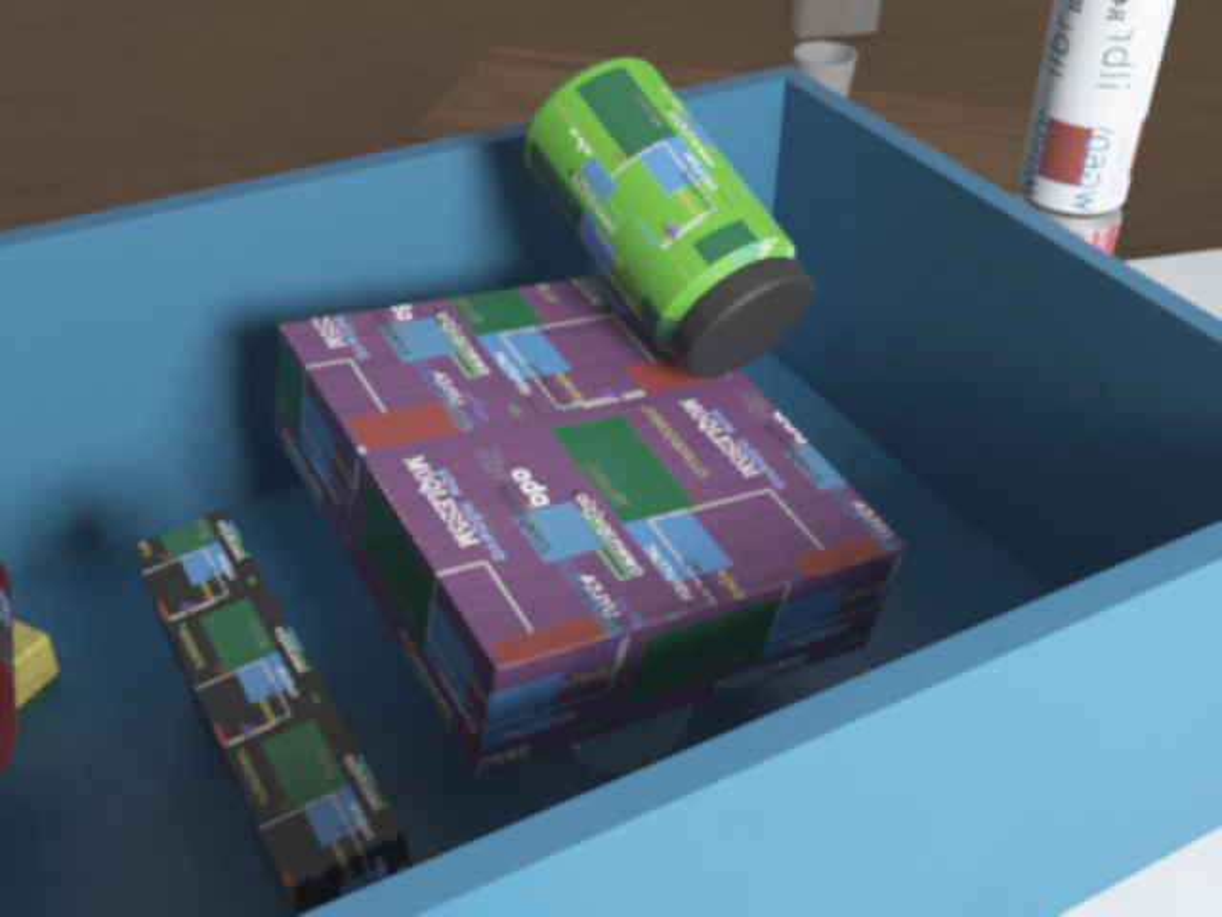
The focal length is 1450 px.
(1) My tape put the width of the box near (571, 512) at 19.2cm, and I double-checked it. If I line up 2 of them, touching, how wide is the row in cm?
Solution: 38.4
